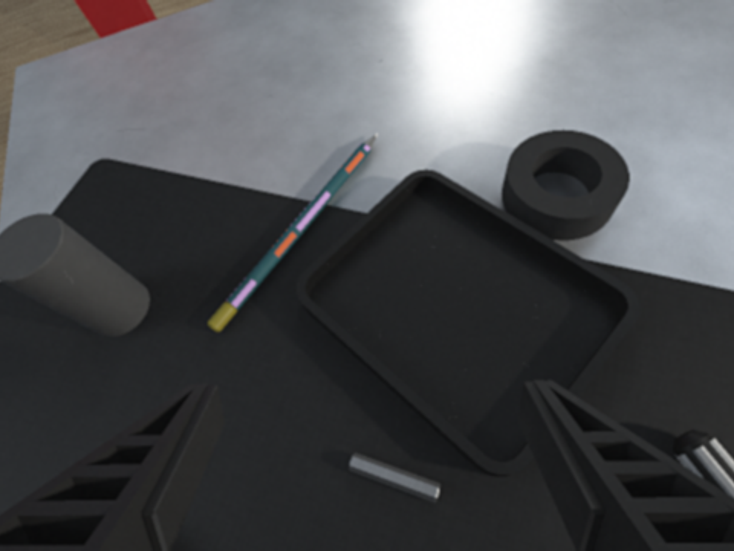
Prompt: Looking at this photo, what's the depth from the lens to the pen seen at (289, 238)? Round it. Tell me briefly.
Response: About 23 cm from the camera.

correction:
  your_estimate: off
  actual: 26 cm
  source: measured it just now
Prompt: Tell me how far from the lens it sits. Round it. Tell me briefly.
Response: That's 26 cm.

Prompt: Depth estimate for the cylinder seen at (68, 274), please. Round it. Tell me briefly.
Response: The depth is 20 cm.

